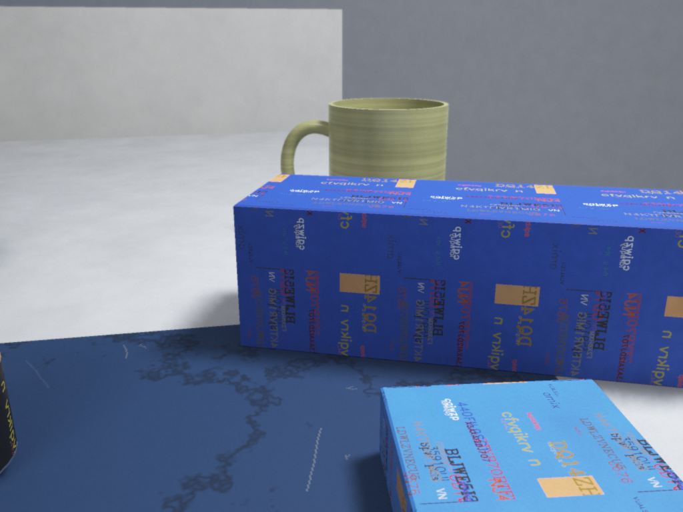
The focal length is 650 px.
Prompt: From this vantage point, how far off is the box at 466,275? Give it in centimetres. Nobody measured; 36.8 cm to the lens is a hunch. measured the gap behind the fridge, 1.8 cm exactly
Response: approx. 28.4 cm

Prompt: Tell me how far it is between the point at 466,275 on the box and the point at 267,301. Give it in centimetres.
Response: approx. 9.4 cm

